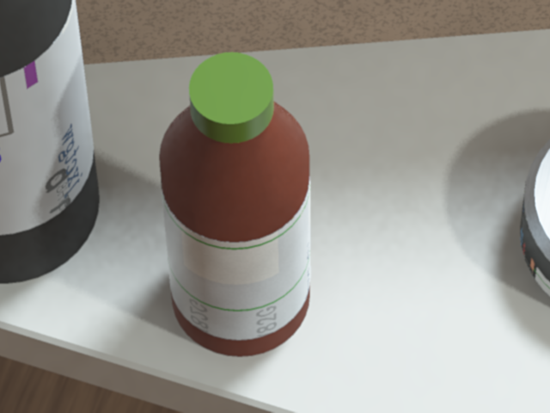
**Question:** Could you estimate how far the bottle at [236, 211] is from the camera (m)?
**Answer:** The depth is 1.055 m.

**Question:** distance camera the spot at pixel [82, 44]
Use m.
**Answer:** Somewhere near 1.207 m.

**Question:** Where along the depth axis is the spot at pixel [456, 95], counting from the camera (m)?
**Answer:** 1.211 m.

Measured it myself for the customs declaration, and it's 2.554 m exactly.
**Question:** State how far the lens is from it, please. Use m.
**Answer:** According to the information above, 2.554 m.

